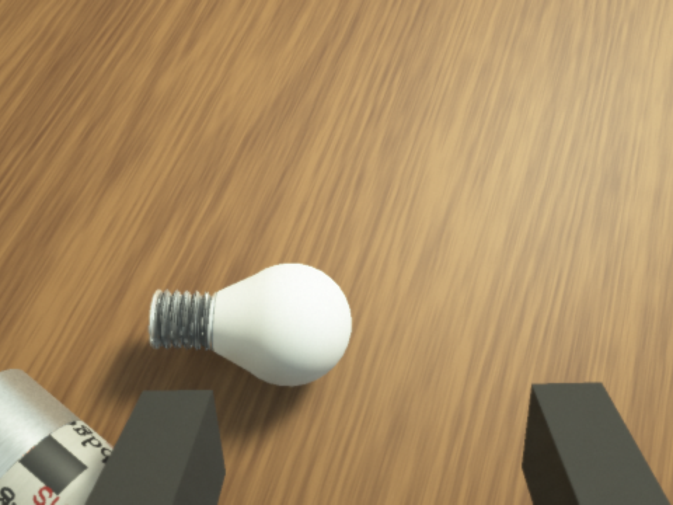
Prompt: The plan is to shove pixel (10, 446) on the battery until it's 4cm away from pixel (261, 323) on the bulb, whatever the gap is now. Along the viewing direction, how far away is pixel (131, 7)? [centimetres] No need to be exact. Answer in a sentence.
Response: The camera is separated from pixel (131, 7) by 19cm.

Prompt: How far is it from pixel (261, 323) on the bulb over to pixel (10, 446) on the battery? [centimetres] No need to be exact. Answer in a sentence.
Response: The vector from pixel (261, 323) on the bulb to pixel (10, 446) on the battery has a length of 5cm.

